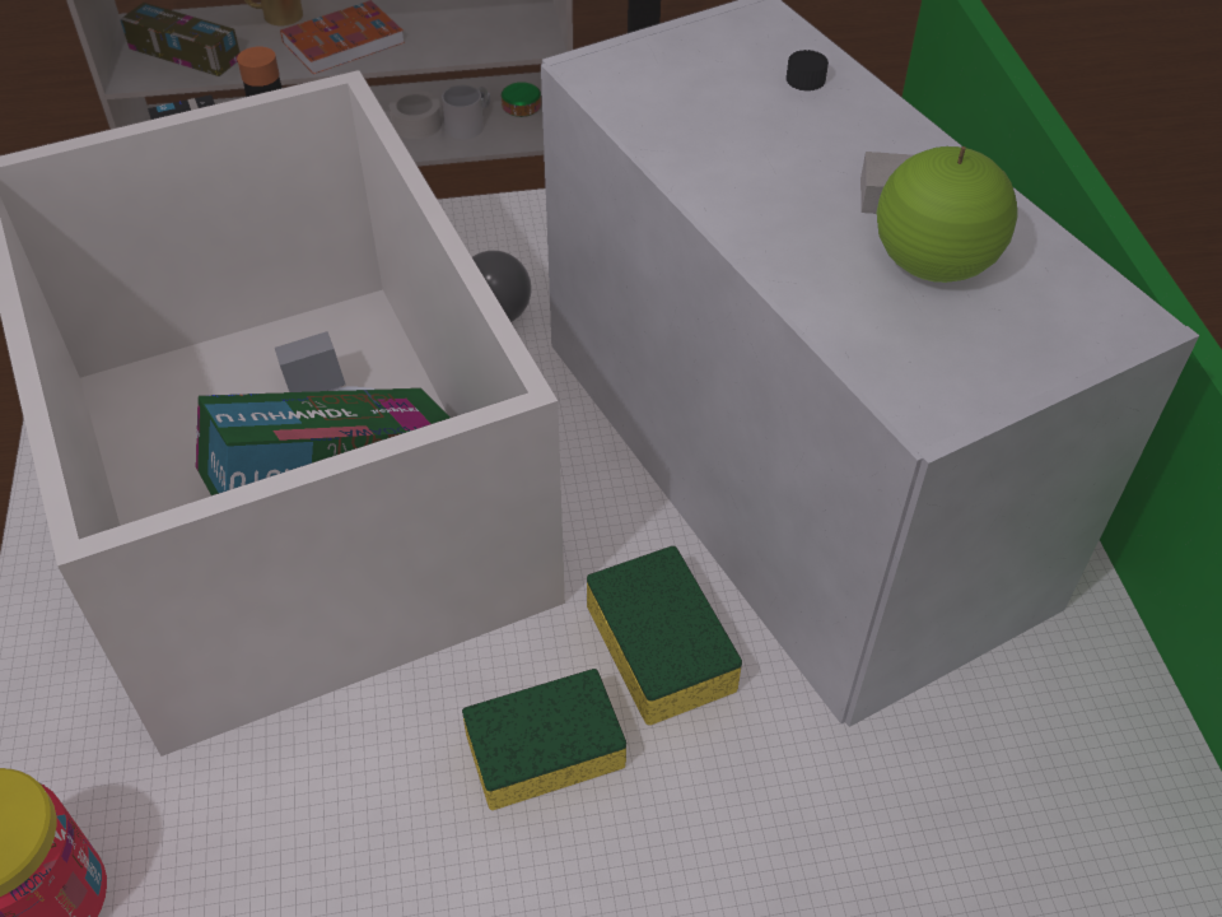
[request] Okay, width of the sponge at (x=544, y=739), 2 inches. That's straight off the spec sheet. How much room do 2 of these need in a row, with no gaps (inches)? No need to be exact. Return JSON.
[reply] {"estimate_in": 4}
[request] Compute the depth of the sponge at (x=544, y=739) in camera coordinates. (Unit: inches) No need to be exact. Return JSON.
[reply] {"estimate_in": 24}
